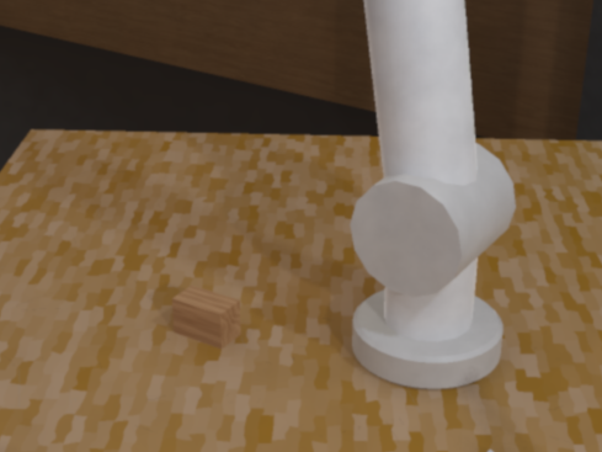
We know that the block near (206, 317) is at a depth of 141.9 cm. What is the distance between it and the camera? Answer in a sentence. I'll go with the given 141.9 cm.
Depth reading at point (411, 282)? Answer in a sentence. It's 129.9 cm away.
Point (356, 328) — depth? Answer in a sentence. That's 139 cm.
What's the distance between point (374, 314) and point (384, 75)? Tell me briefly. 33 cm
